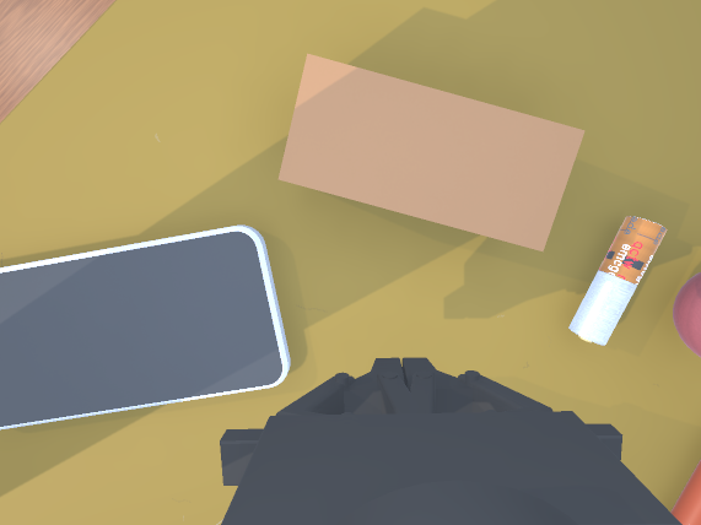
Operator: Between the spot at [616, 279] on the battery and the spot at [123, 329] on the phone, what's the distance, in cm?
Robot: 19.7 cm
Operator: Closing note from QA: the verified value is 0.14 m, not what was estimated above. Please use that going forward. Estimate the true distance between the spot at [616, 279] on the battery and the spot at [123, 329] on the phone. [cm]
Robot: 14 cm
